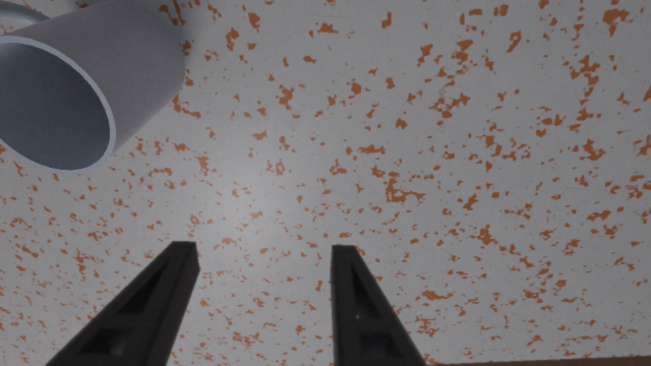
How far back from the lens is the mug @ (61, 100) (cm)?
25.1 cm
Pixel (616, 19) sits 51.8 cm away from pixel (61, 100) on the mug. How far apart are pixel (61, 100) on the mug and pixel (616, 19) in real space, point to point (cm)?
51.8 cm
